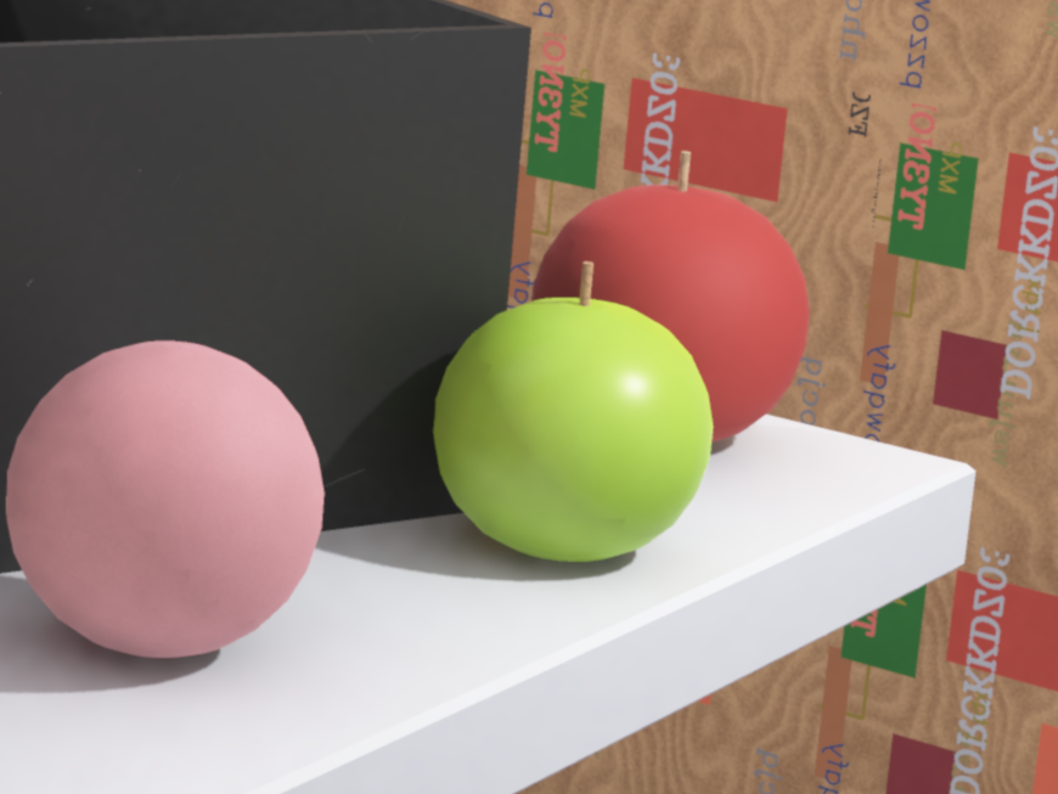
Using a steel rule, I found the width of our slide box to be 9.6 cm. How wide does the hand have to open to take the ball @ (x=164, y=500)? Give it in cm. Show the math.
Depth ~ 74.4 cm
Endpoints: (10, 530), (319, 468)
Size in the image = sqrt((319 - 10)**2 + (530 - 468)**2) = 315 px
Focal length ~ 3580 px
Physical size = depth * size in the image / focal length = 74.4 * 315 / 3580 = 6.5 cm
